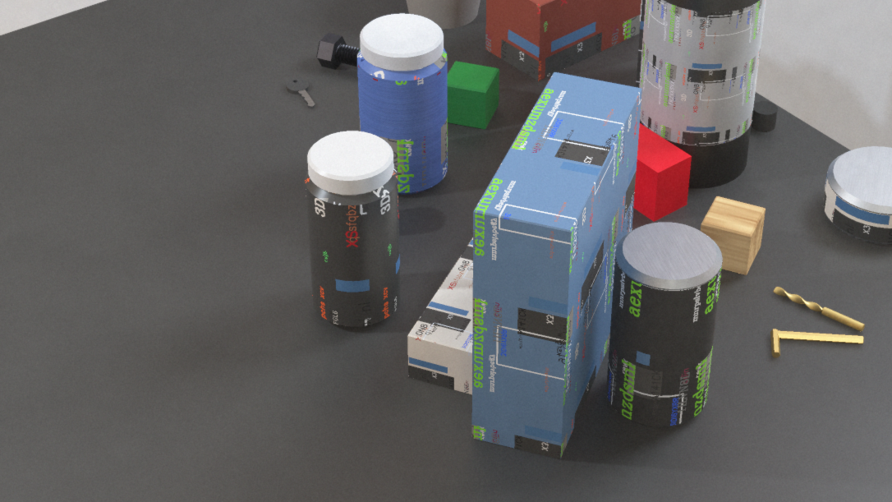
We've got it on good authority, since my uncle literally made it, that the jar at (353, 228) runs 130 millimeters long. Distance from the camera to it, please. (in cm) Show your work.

Physical span = 13.0 cm (from the question)
Opposite edges: (348, 132), (360, 326)
Span in pixels = √((360 - 348)² + (326 - 132)²) = 194 px
Focal length ≈ 1760 px
Distance from the camera = focal length · physical span / span in pixels = 1760 · 13.0 / 194 = 117.9 cm
